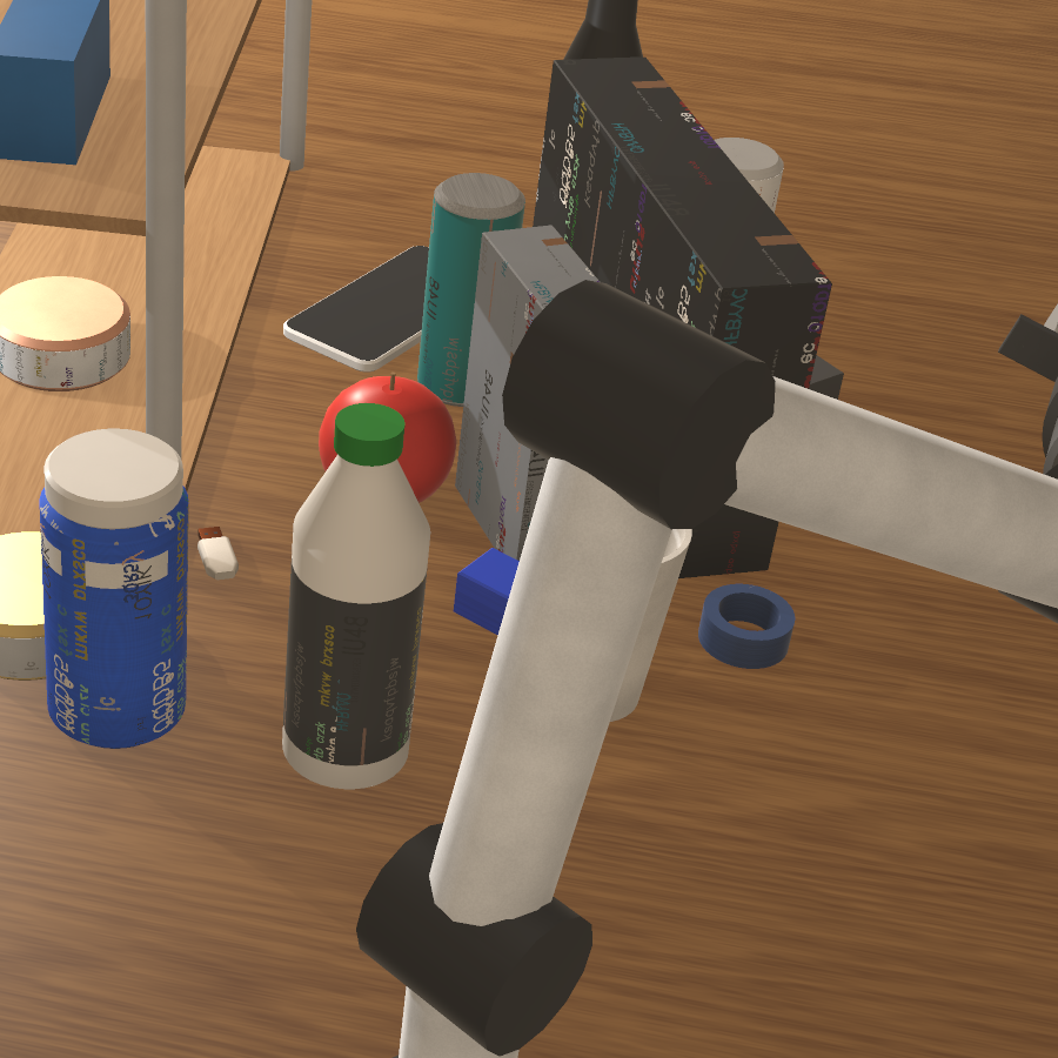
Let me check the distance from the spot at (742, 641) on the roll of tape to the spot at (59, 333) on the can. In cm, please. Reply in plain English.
That's roughly 43.8 centimeters.
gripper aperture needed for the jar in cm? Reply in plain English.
Somewhere near 6.6 centimeters.
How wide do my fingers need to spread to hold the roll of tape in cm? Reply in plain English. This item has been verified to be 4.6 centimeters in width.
4.6 centimeters
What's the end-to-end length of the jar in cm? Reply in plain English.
15.4 centimeters.
